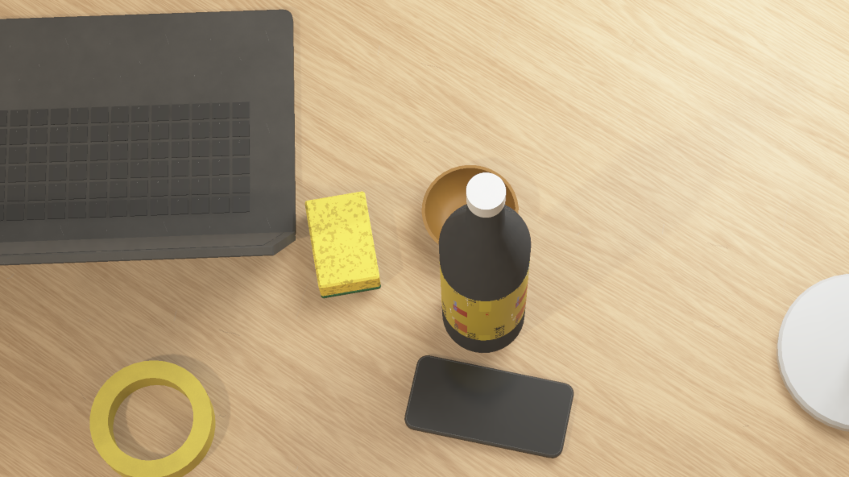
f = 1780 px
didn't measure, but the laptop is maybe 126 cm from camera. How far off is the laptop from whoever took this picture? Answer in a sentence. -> It's roughly 167 cm from the lens.
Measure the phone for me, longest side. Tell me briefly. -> Probably 14 cm.
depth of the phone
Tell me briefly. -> About 160 cm from the camera.
